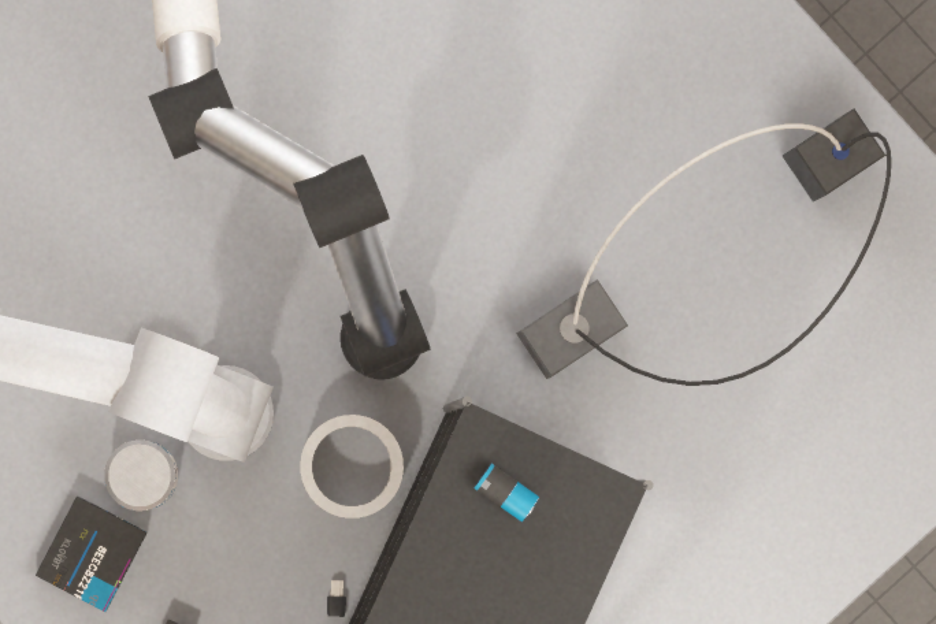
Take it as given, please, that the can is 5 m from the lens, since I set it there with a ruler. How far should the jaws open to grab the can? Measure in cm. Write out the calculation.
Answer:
Distance ≈ 500.0 cm (as stated)
Edges: (104, 474), (177, 474)
Span in the image = 177 - 104 = 73 px
Focal length ≈ 4510 px
Actual span = distance * span in the image / focal length = 500.0 * 73 / 4510 = 8.1 cm
